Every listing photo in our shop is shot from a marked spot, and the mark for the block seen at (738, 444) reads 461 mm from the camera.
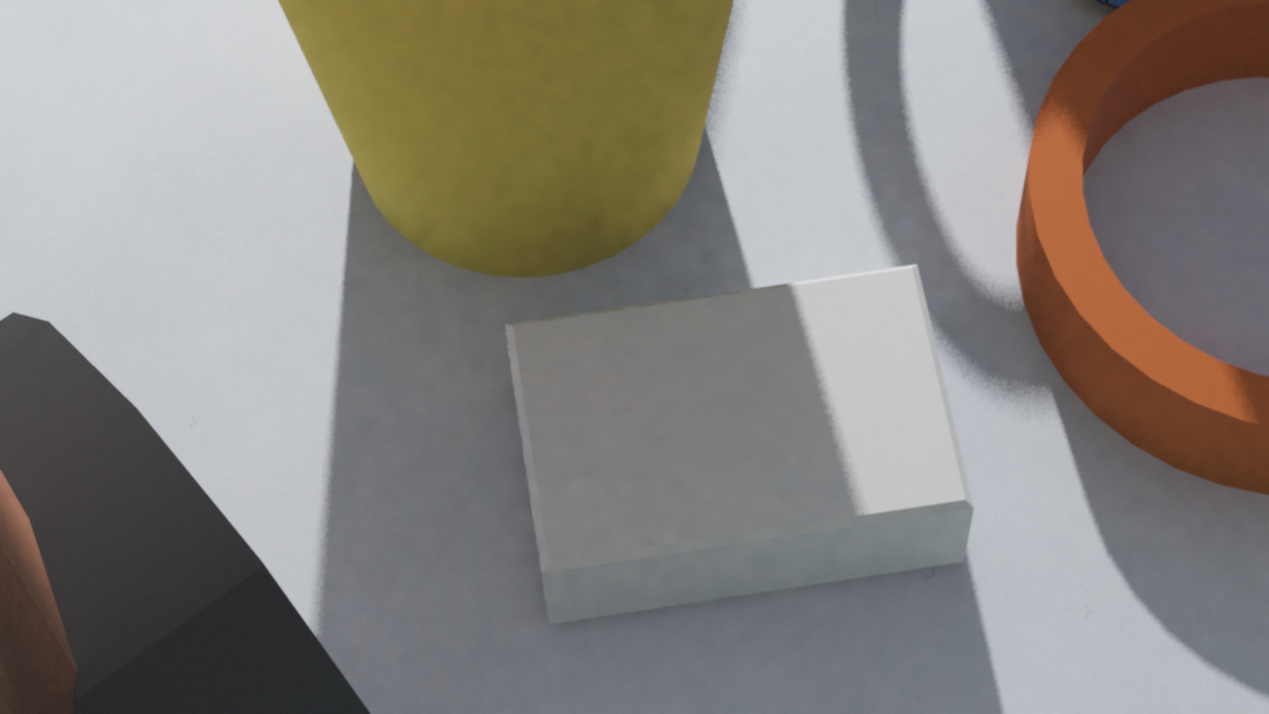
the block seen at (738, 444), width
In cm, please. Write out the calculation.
Distance: about 46.1 cm, as given
Edges: (526, 474), (950, 410)
Span in pixels = sqrt((950 - 526)^2 + (474 - 410)^2) = 429 px
Focal length: about 2840 px
Actual span = distance * span in pixels / focal length = 46.1 * 429 / 2840 = 7.0 cm
